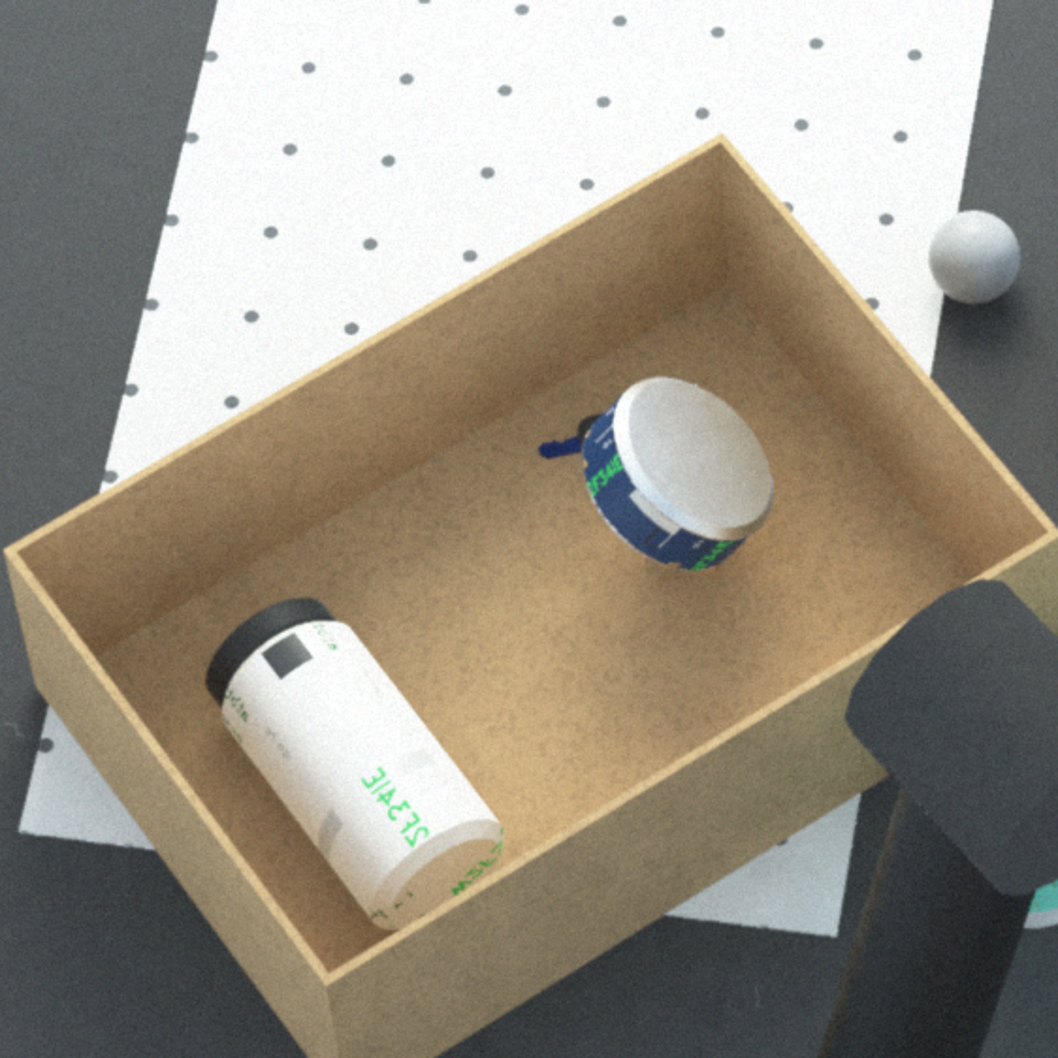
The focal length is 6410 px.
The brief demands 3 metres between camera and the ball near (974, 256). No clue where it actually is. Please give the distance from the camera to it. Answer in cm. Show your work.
Physical size ≈ 4.2 cm
Opposite edges: (929, 256), (1019, 256)
Size in pixels = 1019 - 929 = 90 px
Depth = focal length × physical size / size in pixels = 6410 × 4.2 / 90 = 299.1 cm
